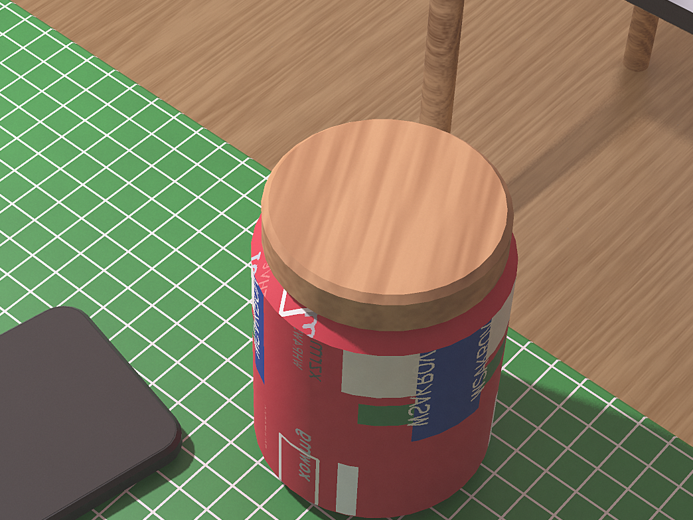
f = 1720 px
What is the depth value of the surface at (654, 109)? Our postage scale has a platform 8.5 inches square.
Its depth is about 70.5 inches.
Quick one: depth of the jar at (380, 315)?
Roughly 18 inches.
